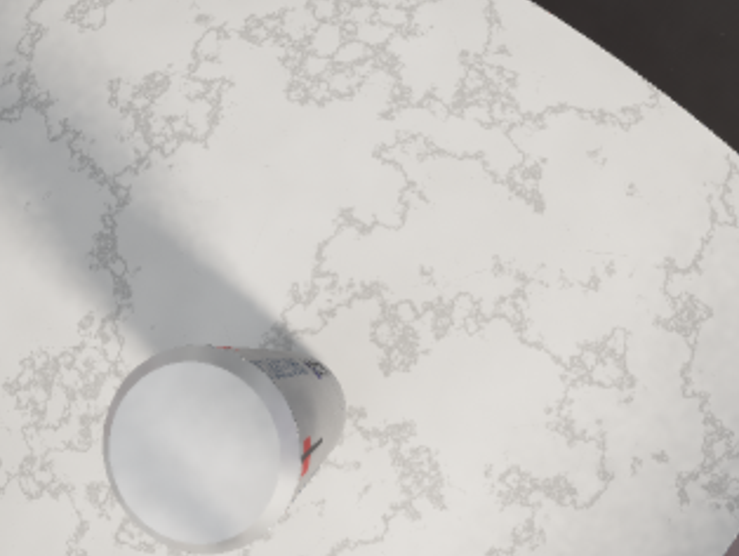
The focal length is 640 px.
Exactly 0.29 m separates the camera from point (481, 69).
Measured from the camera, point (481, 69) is 0.29 m away.
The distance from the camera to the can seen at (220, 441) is 0.14 m.
